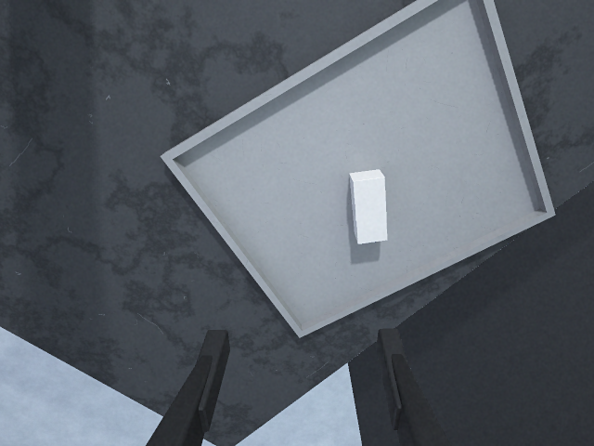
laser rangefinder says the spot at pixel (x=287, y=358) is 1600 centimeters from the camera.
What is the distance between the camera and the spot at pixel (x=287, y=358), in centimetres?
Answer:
Roughly 45.4 centimeters. The 1600 centimeters figure must have the wrong number or unit.
